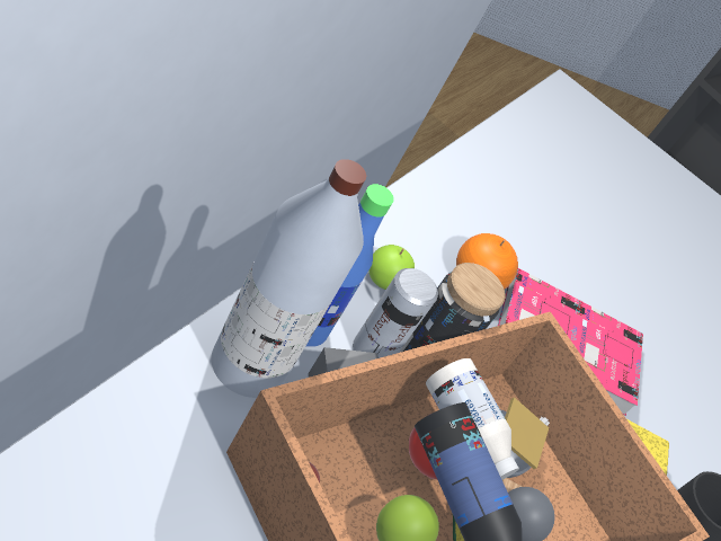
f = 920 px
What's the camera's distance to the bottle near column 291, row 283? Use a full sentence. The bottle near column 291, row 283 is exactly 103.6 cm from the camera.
The camera is separated from the bottle near column 291, row 283 by 103.6 cm.

